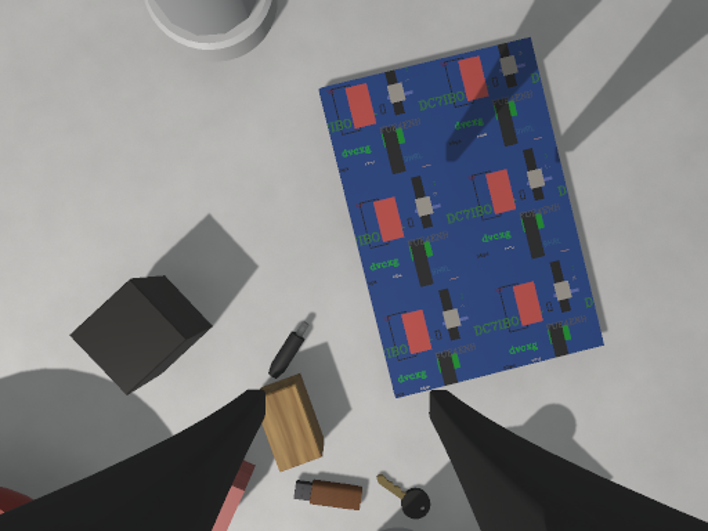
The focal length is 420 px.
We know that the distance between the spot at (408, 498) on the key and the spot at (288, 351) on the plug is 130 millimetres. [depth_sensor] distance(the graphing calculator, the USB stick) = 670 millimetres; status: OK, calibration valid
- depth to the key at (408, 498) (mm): 285
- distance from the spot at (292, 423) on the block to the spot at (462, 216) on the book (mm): 171
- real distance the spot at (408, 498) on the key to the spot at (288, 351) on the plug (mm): 130
